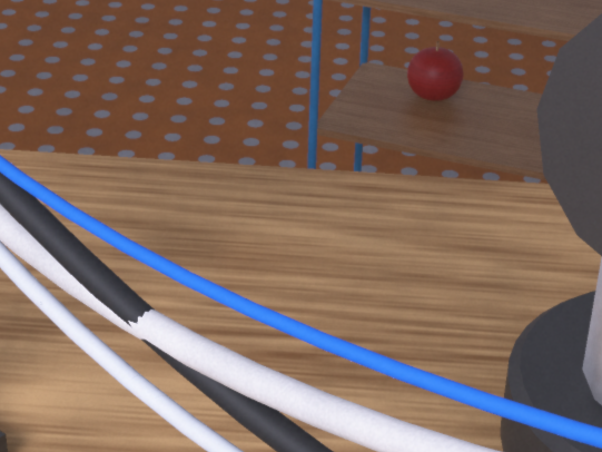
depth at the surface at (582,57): 40.1cm
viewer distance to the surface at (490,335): 57cm
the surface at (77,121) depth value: 208.9cm
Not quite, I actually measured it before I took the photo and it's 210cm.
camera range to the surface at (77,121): 210cm
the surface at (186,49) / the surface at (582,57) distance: 195.7cm
